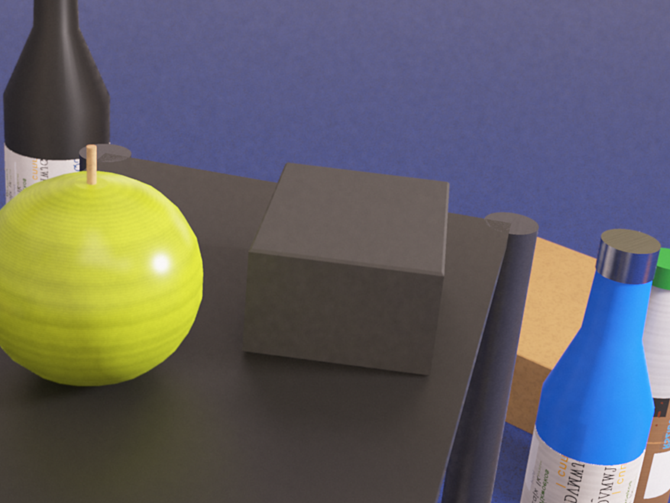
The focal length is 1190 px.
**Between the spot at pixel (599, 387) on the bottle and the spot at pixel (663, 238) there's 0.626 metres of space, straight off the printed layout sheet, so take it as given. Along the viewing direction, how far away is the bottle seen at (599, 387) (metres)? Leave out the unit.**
0.613

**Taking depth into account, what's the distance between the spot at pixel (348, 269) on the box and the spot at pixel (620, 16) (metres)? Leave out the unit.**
1.872

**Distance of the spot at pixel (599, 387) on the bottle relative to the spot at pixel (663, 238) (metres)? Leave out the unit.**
0.626

